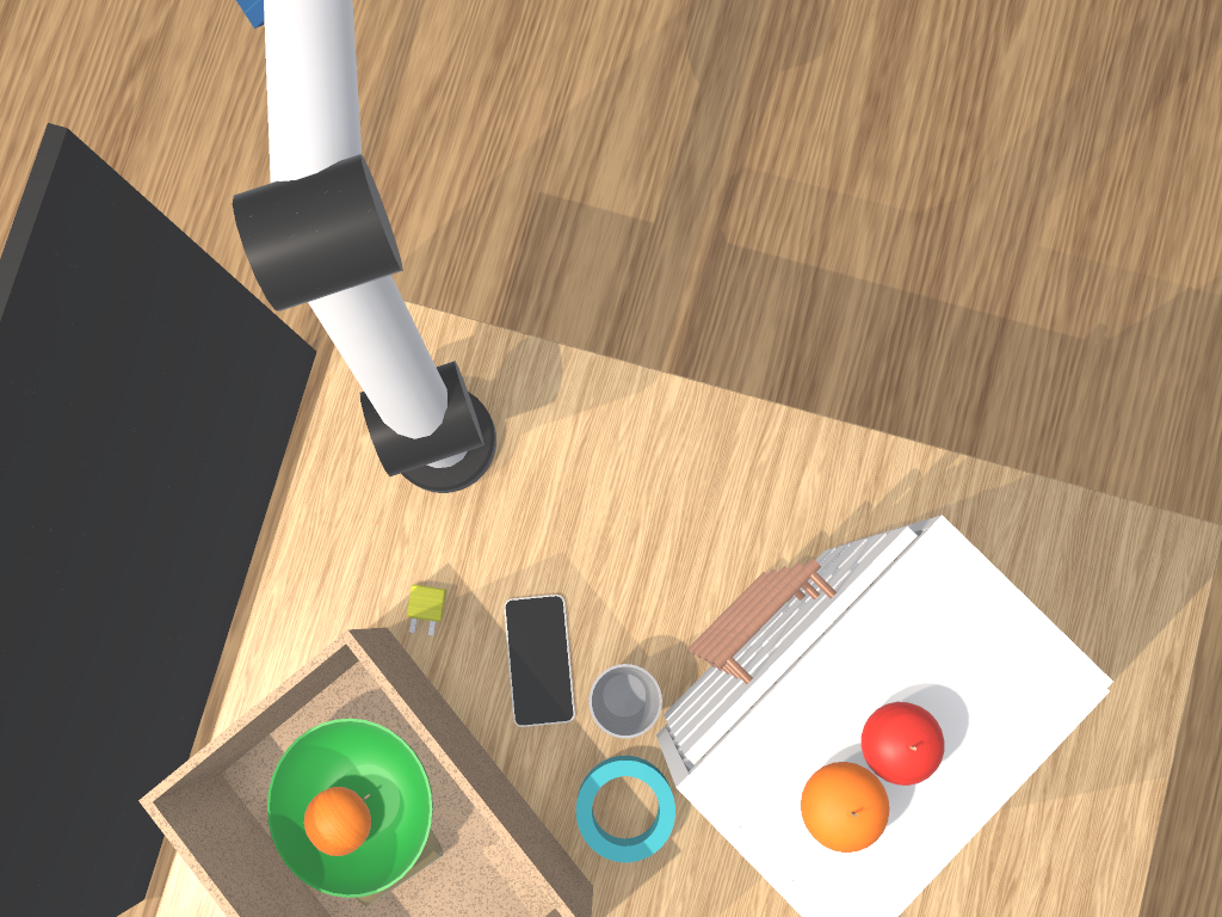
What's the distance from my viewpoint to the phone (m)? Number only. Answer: 1.44
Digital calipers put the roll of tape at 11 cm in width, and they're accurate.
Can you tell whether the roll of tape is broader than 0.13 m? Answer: no
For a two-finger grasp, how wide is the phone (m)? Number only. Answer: 0.07
